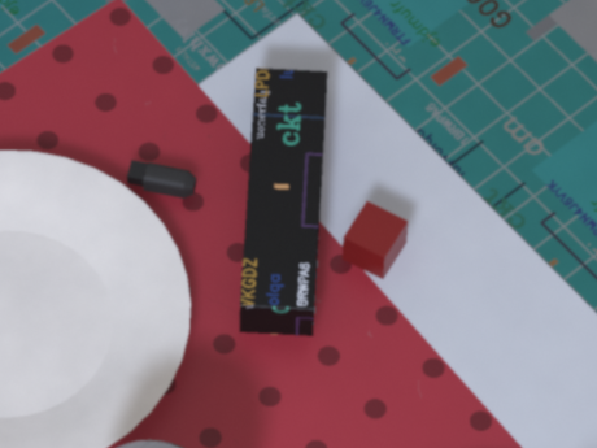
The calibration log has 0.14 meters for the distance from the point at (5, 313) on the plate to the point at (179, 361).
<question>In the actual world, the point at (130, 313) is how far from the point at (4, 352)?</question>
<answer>0.1 meters</answer>
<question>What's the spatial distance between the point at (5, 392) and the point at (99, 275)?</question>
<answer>0.12 meters</answer>
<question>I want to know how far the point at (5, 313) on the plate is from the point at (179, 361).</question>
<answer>0.14 meters</answer>
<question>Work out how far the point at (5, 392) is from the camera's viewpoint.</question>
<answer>2.79 meters</answer>
